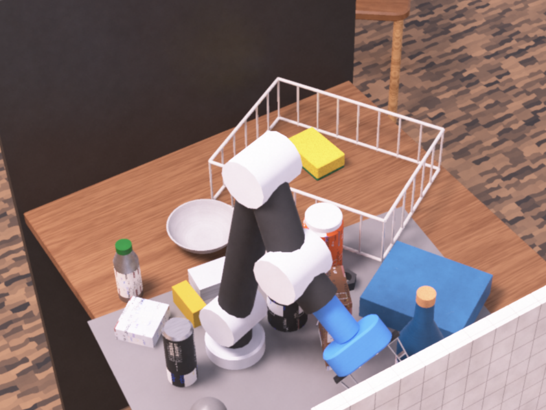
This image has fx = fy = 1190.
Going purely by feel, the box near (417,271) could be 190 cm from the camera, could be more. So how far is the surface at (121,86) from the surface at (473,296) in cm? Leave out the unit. 79
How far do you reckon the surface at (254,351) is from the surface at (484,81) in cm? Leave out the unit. 205
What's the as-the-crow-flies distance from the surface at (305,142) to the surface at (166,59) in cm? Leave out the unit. 34
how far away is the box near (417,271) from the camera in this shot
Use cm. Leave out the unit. 219
